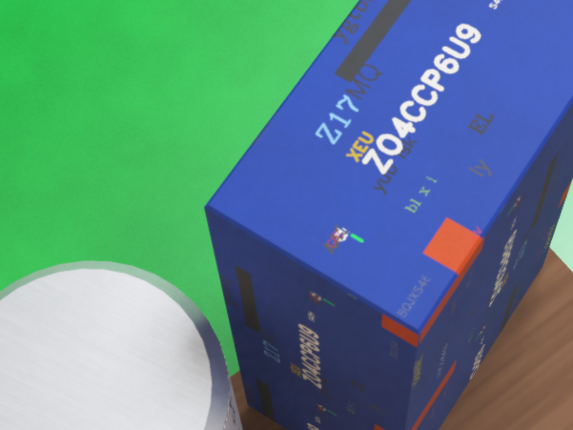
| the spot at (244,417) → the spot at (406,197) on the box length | 16.3 cm |
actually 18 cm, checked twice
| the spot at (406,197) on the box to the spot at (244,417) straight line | 18 cm |
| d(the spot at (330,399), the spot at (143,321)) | 7.2 cm |
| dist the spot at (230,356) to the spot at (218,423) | 13.4 cm |
